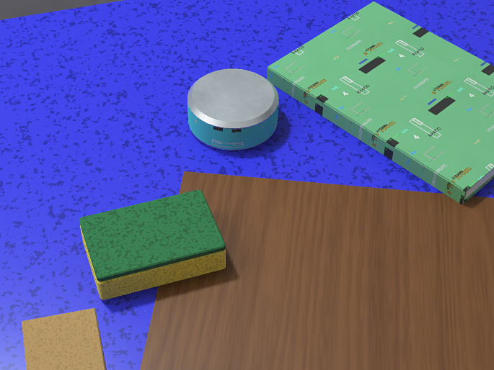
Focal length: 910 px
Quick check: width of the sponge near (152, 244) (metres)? 0.073
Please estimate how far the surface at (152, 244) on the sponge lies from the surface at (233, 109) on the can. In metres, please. 0.172
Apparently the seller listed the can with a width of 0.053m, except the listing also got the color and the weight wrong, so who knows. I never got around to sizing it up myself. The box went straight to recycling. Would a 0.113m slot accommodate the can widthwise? yep
